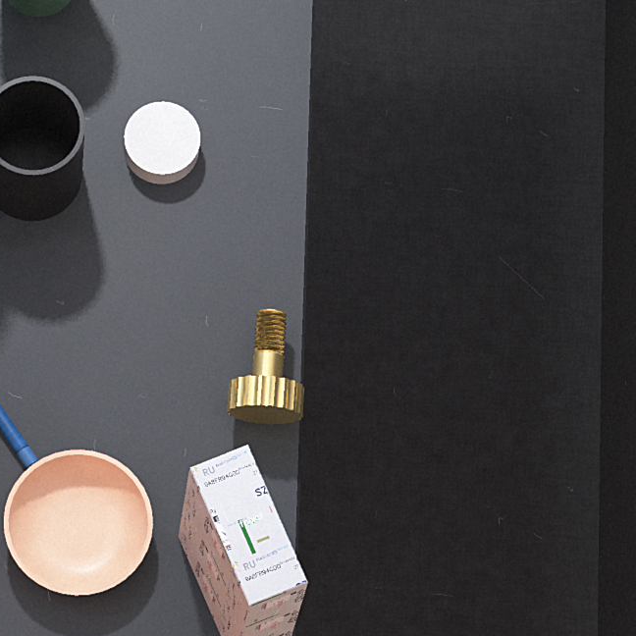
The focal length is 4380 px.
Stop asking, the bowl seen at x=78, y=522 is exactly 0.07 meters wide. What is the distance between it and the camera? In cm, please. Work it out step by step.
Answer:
Real span ~ 7.0 cm (as stated)
Edge pixels: (4, 522), (152, 522)
Apparent span = 152 - 4 = 148 px
Depth = focal length * real span / apparent span = 4380 * 7.0 / 148 = 207.2 cm
